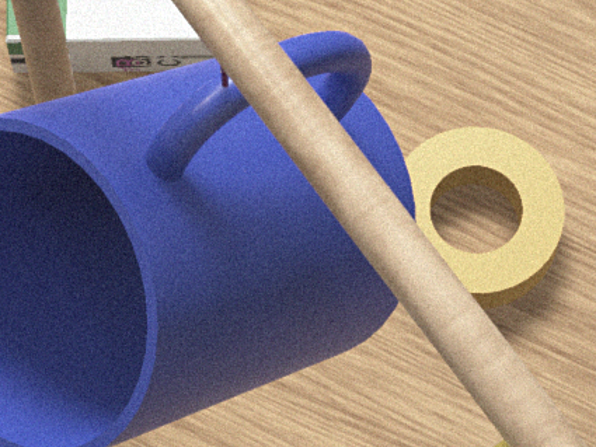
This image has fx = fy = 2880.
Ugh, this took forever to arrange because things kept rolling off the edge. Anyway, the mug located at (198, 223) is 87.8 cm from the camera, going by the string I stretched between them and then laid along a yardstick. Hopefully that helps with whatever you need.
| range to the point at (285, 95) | 79.5 cm |
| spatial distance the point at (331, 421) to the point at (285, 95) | 52.1 cm |
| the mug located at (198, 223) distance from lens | 87.8 cm |
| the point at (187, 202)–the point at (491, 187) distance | 47.3 cm |
